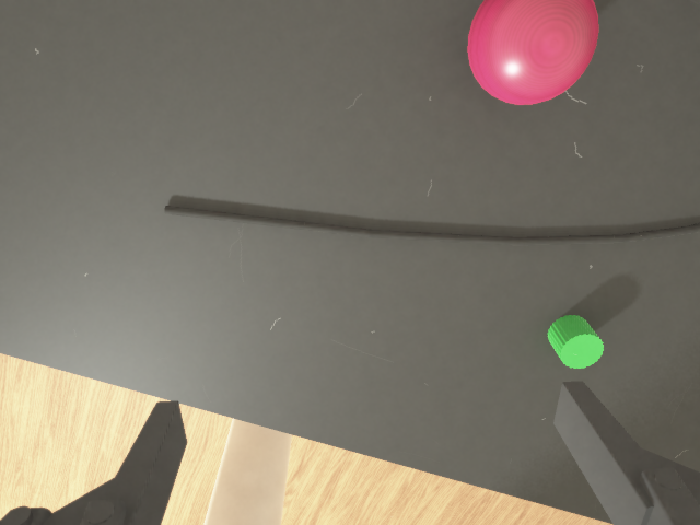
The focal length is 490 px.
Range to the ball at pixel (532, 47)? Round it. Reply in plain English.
Depth: 0.14 meters.
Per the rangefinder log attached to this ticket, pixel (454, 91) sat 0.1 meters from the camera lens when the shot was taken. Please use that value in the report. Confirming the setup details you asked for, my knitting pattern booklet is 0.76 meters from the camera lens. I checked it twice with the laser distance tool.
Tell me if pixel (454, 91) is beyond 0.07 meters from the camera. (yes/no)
Yes.
